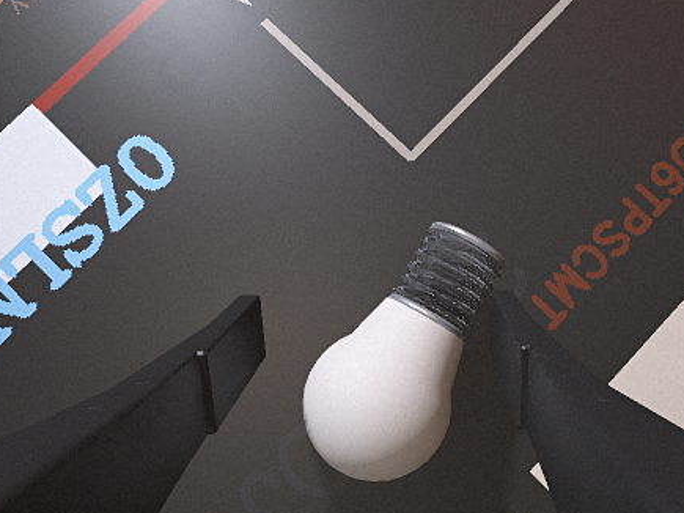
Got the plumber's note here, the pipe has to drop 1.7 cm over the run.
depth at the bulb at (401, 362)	13.6 cm
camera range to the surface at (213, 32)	19.9 cm
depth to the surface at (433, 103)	18.6 cm
